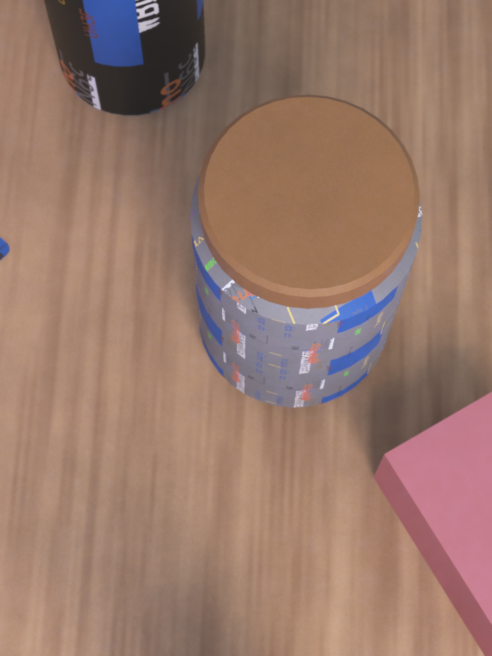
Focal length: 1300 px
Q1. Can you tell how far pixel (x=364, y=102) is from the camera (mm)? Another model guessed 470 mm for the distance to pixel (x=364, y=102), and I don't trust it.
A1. 586 mm

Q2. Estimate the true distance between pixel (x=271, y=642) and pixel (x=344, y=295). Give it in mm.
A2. 160 mm

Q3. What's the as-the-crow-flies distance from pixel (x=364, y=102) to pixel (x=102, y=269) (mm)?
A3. 141 mm

